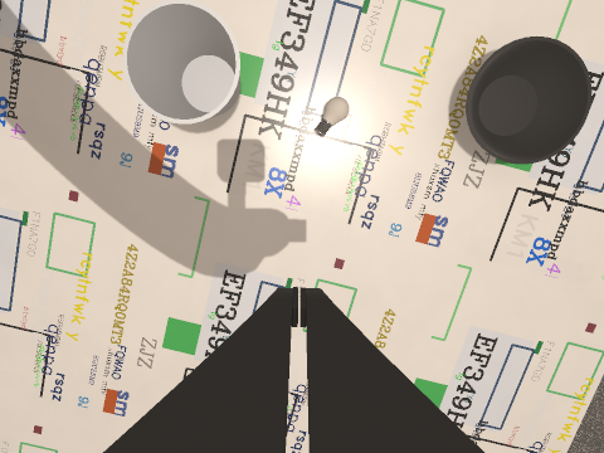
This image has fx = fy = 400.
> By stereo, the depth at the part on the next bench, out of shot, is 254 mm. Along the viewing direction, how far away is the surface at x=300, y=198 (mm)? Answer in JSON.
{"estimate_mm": 379}
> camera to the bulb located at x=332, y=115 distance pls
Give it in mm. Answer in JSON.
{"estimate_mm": 346}
